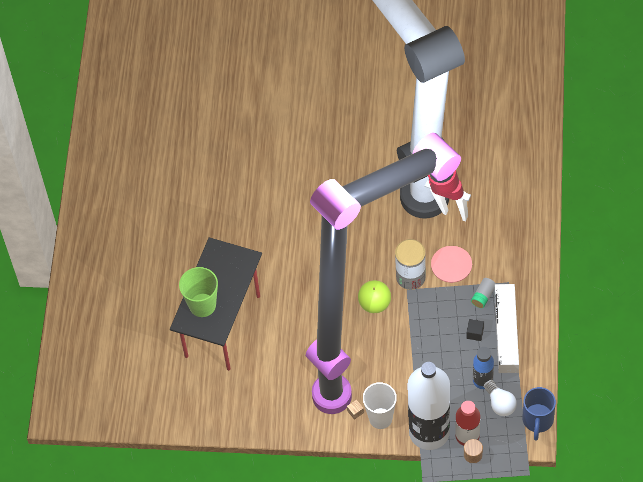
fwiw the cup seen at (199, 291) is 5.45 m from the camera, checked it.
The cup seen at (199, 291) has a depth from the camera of 5.45 m.
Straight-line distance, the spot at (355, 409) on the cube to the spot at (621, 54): 2.05 m.
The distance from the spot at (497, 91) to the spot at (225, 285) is 0.96 m.
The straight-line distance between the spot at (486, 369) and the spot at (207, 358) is 0.69 m.
